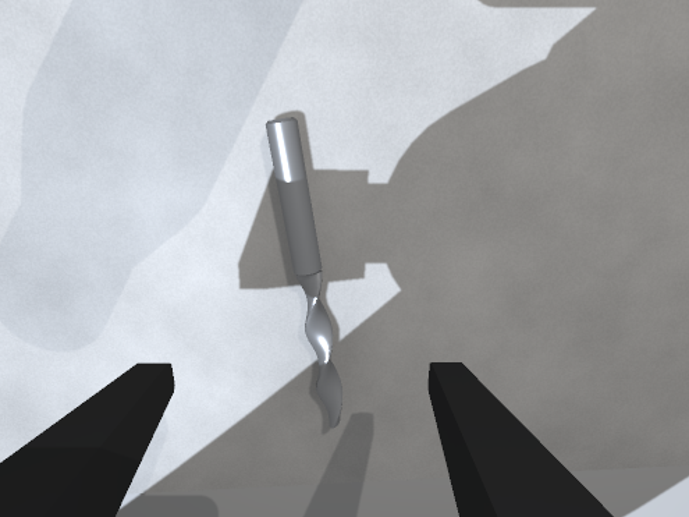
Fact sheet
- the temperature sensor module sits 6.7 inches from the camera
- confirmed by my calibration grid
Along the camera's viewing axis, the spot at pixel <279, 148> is 4.8 inches out.
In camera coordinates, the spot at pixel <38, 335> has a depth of 6.1 inches.
